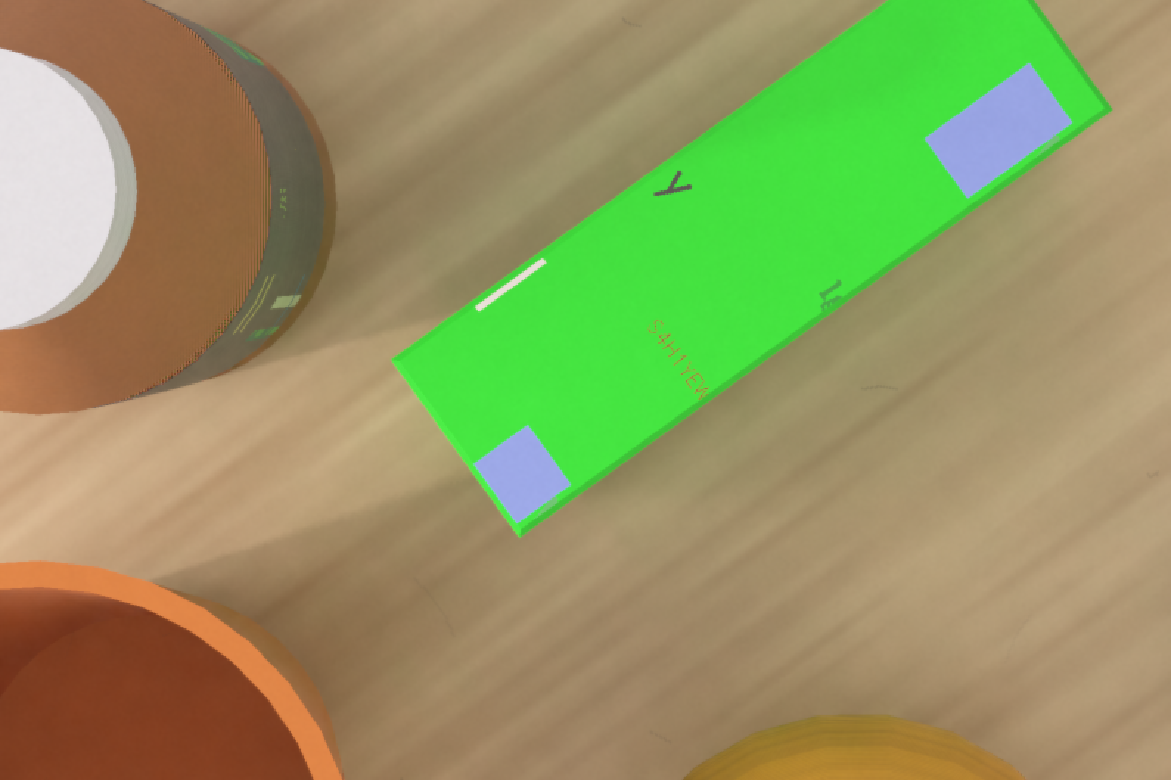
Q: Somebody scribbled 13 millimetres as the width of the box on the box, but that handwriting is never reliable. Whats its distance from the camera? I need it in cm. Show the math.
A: Physical size ≈ 2.6 cm
Opposite edges: (687, 145), (816, 323)
Size in the image = √((816 - 687)² + (323 - 145)²) = 220 px
Focal length ≈ 3430 px
Depth = focal length · physical size / size in the image = 3430 · 2.6 / 220 = 40.5 cm
